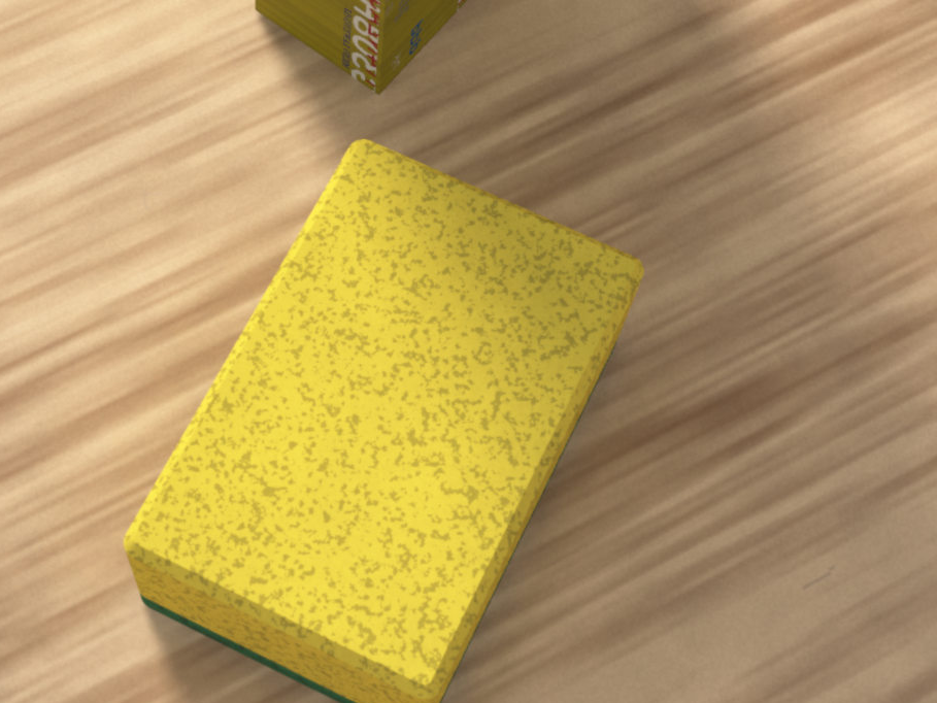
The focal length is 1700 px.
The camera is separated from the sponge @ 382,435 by 31.2 cm.
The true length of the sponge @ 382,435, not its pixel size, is 10.1 cm.
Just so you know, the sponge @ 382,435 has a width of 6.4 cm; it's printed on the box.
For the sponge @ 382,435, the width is 6.4 cm.
